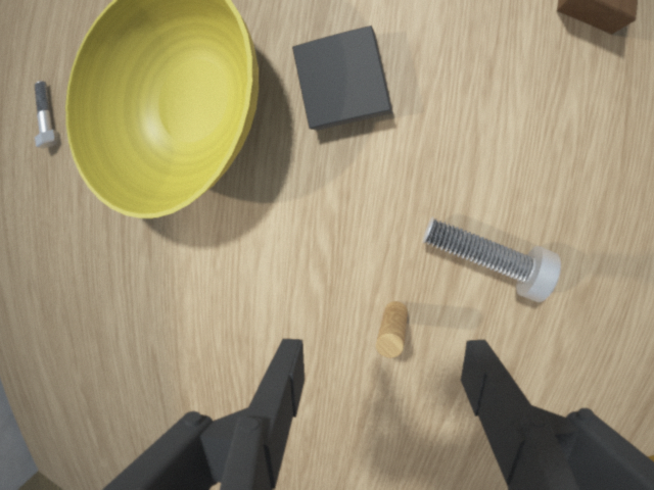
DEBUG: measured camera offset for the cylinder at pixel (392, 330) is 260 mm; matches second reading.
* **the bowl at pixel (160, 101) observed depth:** 317 mm
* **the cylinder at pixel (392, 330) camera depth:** 260 mm
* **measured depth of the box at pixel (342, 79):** 256 mm
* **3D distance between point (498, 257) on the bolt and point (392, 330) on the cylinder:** 92 mm
